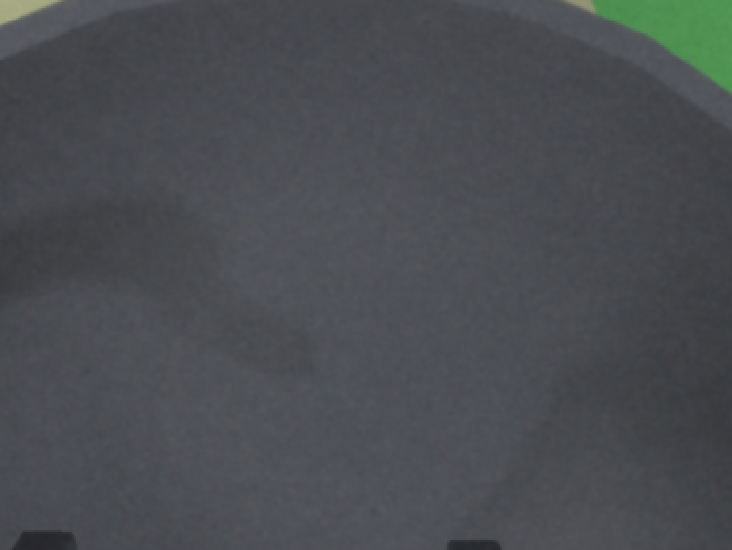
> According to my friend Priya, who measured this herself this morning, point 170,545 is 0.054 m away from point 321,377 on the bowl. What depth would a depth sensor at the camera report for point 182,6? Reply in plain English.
That's 0.085 m.
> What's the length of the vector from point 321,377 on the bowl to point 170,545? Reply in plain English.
I get 0.054 m.
